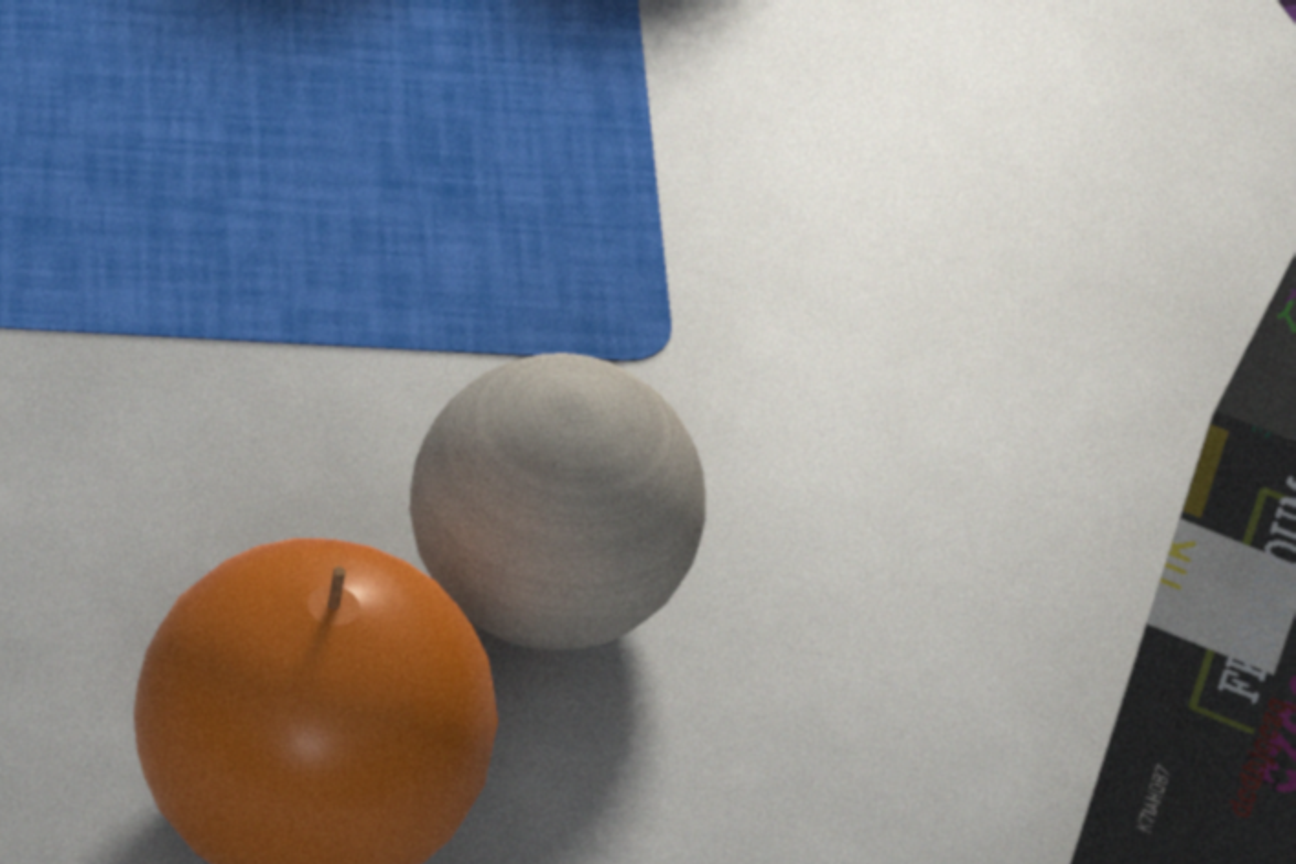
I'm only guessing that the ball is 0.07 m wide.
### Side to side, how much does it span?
About 0.06 m

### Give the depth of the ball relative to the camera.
About 1.23 m

